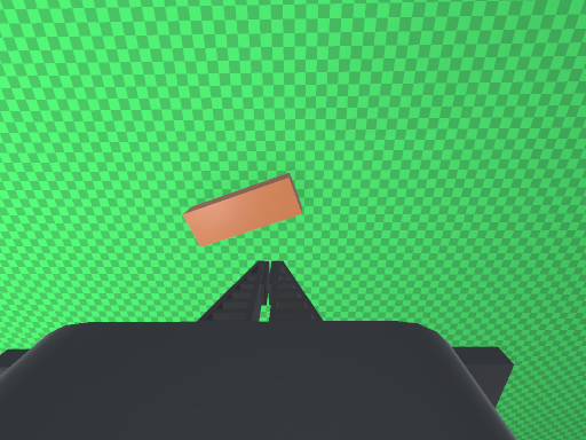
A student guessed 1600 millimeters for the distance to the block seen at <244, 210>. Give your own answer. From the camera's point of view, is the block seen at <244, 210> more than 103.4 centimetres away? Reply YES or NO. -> NO
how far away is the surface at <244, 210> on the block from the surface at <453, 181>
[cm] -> That's roughly 19.7 centimetres.
